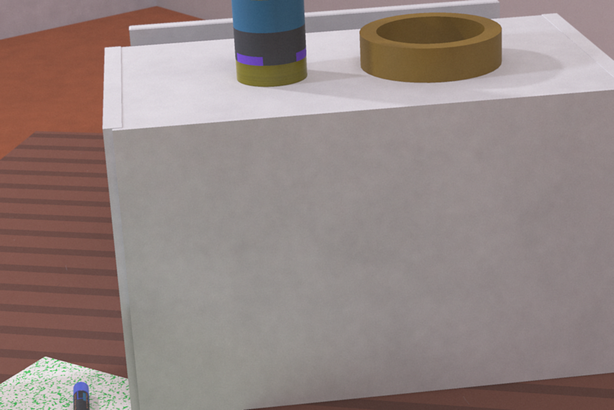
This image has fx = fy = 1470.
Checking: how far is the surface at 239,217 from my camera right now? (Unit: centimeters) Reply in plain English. 96 centimeters from the camera.
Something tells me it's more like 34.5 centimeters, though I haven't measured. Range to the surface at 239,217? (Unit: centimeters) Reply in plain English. The depth is 96 centimeters.
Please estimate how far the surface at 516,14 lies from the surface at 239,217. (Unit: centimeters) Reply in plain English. The distance is about 279 centimeters.
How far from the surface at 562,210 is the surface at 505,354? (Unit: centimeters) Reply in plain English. Somewhere around 11 centimeters.
